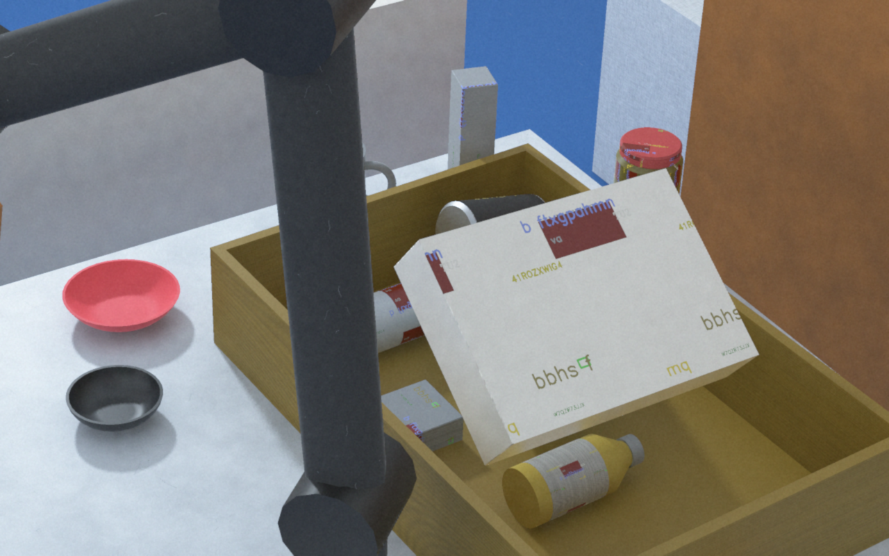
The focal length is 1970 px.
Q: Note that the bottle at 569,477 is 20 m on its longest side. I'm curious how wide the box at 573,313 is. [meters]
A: 0.21 m.
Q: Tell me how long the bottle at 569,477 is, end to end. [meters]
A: 20 m can't be right. It looks like about 0.14 m.
